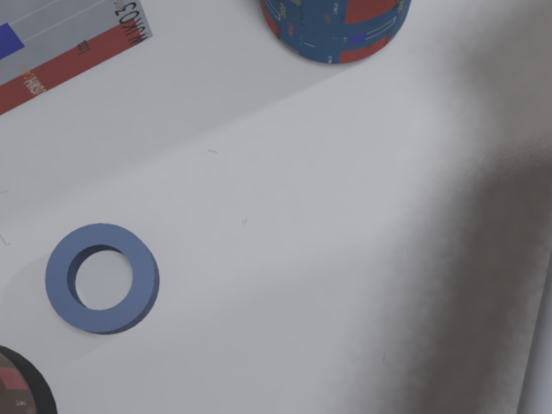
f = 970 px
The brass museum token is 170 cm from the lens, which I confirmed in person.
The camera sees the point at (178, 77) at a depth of 51.1 cm.
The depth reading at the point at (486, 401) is 47.5 cm.
